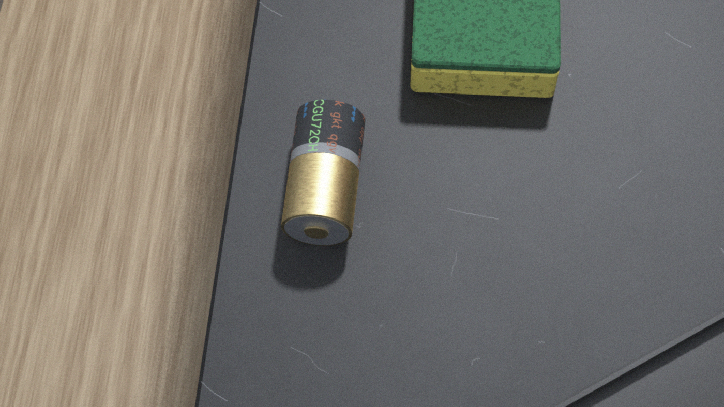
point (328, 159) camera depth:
67.1 centimetres
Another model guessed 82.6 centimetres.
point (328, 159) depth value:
67.1 centimetres
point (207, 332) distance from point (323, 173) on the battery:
9 centimetres
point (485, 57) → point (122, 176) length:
76.6 centimetres
